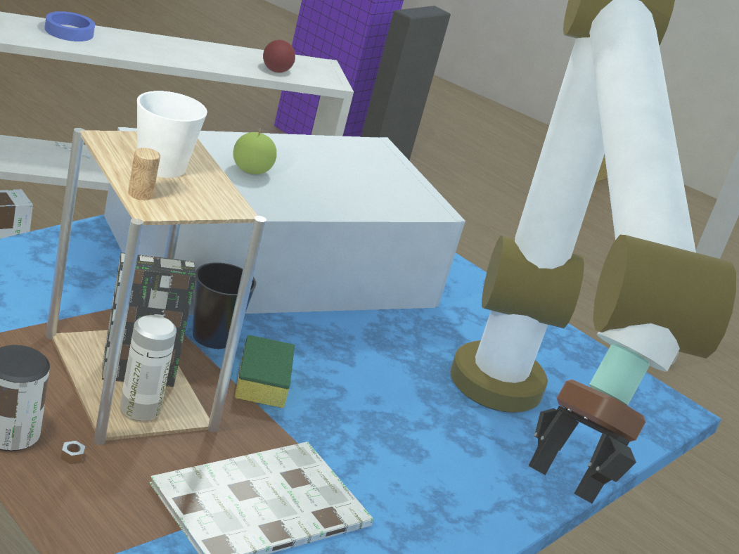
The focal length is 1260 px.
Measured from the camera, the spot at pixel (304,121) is 4.4 m away.
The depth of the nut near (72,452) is 1.5 m.
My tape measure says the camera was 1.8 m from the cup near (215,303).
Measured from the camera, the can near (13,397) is 1.5 m away.
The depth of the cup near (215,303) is 1.8 m.
